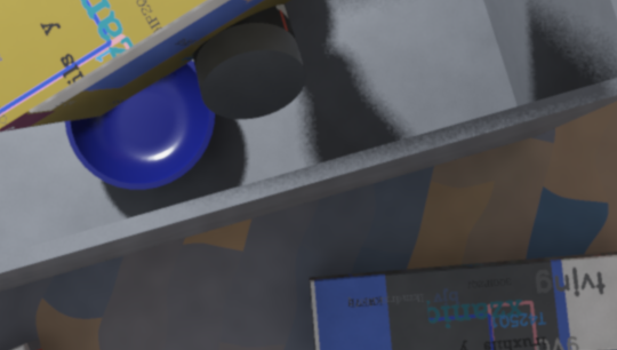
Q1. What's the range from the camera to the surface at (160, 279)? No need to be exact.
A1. Roughly 48 cm

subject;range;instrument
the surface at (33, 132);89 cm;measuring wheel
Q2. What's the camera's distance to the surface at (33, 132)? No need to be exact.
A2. 89 cm

